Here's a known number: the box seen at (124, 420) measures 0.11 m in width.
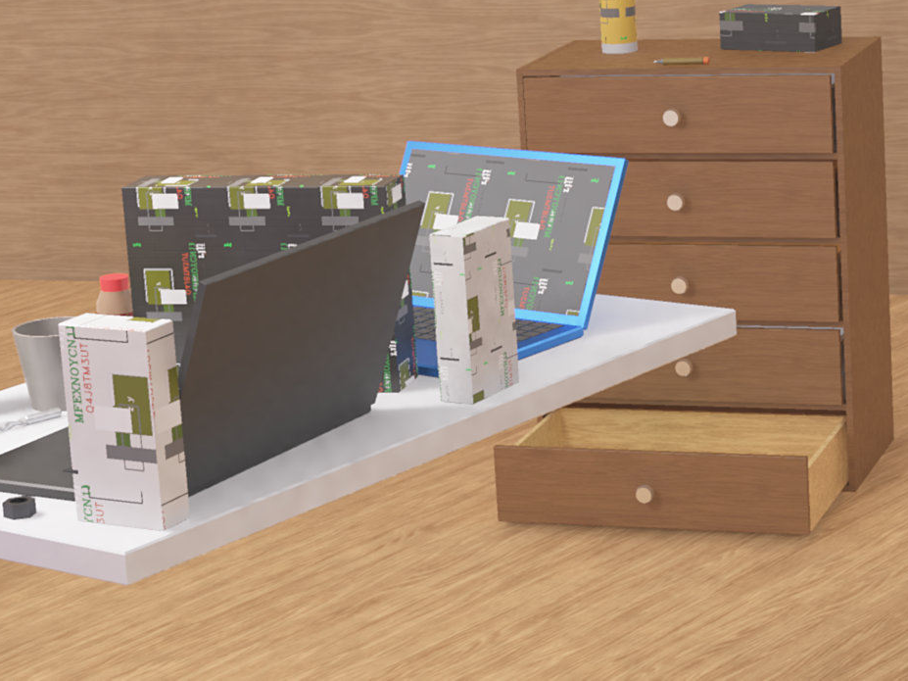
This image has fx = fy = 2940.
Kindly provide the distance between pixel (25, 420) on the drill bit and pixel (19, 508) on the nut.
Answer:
roughly 0.35 m
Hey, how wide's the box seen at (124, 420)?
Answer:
0.11 m
